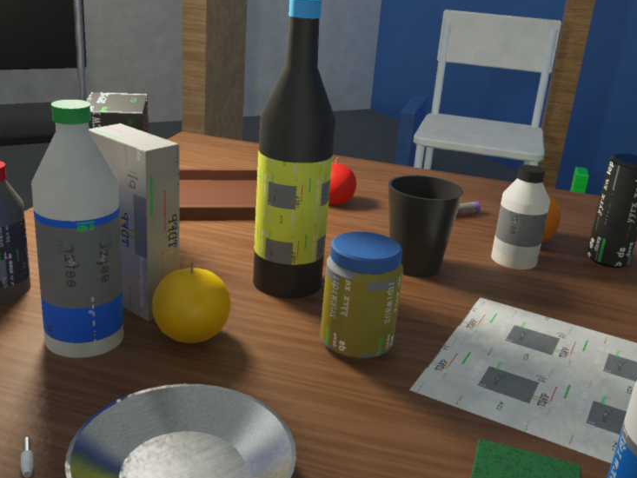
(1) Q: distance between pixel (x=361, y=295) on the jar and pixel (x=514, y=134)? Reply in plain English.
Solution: Measured in 3D, the distance from pixel (x=361, y=295) on the jar to pixel (x=514, y=134) is 213 cm.
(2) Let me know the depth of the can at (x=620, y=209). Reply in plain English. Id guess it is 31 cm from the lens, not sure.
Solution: In camera coordinates, the can at (x=620, y=209) has a depth of 87 cm.
